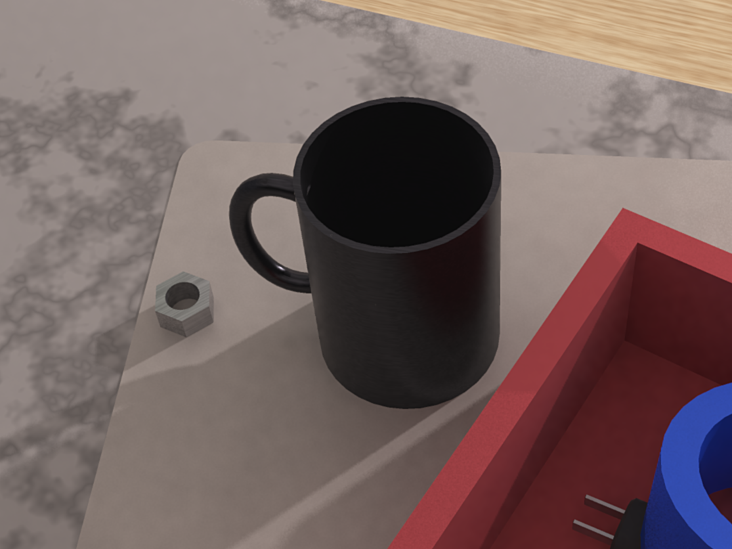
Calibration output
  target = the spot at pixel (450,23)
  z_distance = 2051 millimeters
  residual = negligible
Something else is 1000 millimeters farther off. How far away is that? 3051 millimeters
